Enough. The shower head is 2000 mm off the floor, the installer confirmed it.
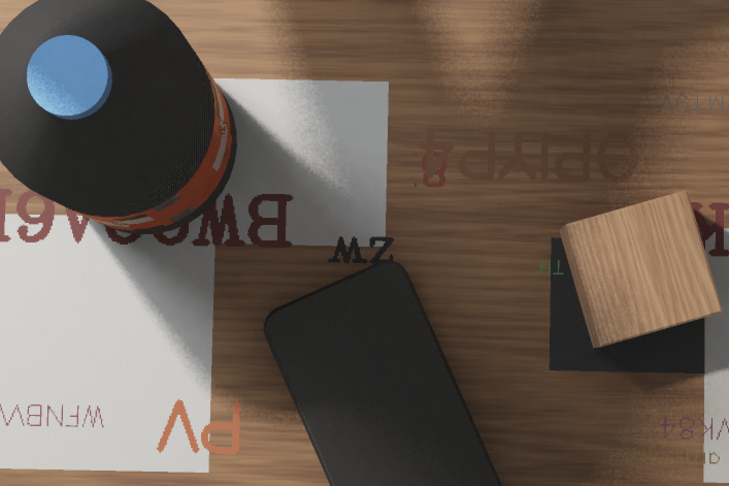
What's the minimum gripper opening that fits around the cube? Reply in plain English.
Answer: 61 mm or so.
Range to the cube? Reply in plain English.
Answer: Roughly 1293 mm from the viewpoint.
